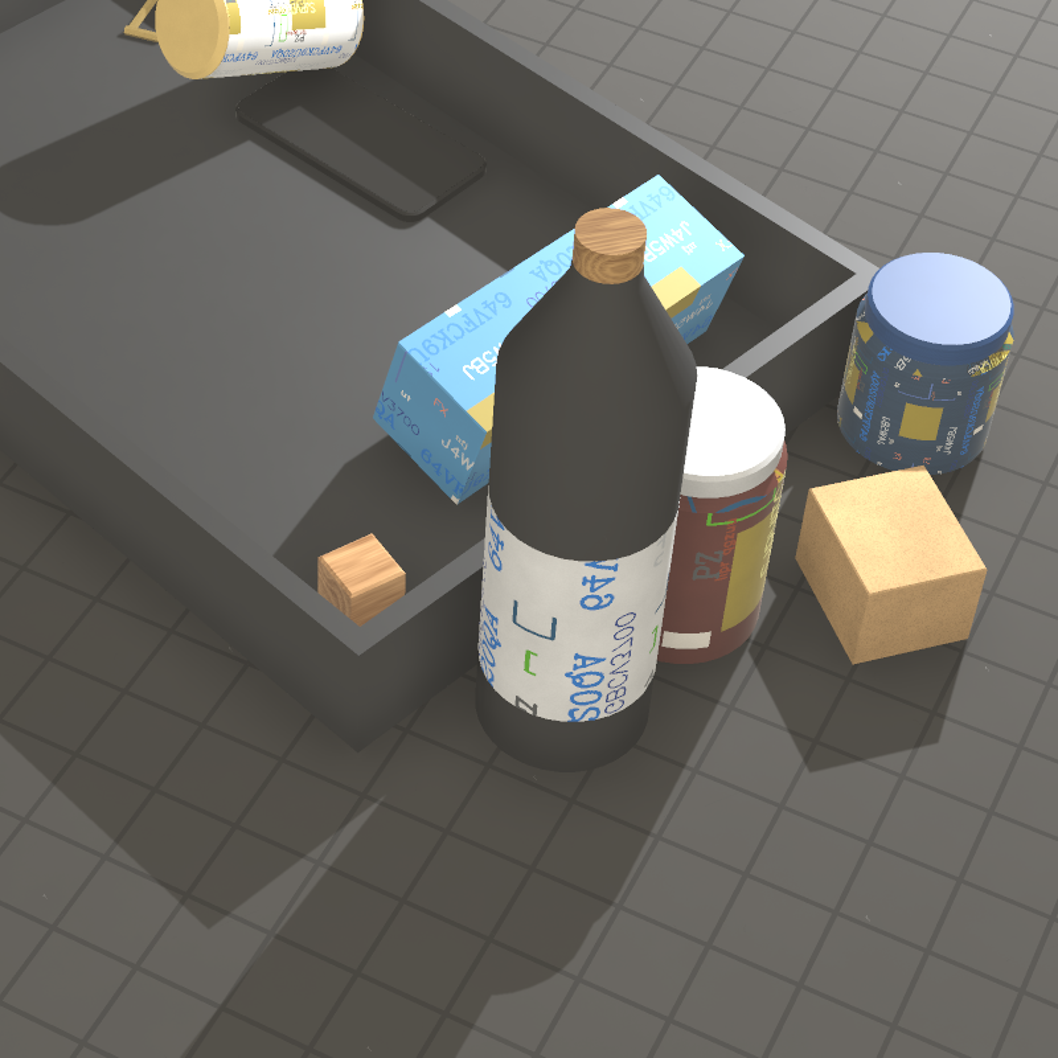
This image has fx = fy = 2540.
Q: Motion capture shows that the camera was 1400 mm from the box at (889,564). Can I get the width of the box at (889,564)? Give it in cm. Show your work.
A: Depth = 140.0 cm (as stated)
Edge pixels: (809, 581), (971, 545)
Size in the image = sqrt((971 - 809)**2 + (581 - 545)**2) = 166 px
True size = depth * size in the image / focal length = 140.0 * 166 / 2540 = 9.1 cm
